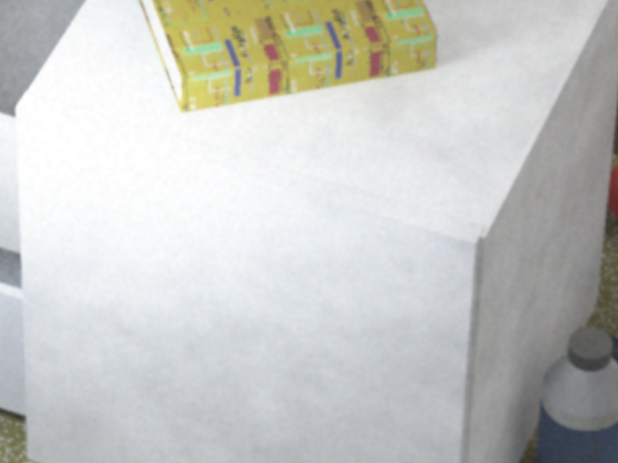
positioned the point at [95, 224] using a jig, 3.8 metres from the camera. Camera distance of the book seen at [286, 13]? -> Approx. 3.76 metres.
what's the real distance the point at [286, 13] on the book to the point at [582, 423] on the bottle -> Approx. 0.48 metres.
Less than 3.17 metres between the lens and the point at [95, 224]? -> No.
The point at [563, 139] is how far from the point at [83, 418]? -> Approx. 0.51 metres.
